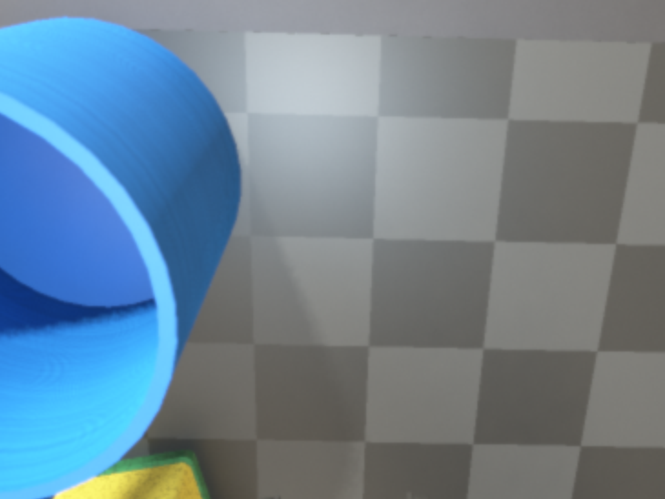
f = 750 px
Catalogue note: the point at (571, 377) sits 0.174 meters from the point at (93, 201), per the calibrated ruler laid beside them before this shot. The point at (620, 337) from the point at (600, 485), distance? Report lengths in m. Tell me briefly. It comes to 0.064 meters.
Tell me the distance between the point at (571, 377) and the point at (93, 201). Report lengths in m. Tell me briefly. You said it's 0.174 meters.
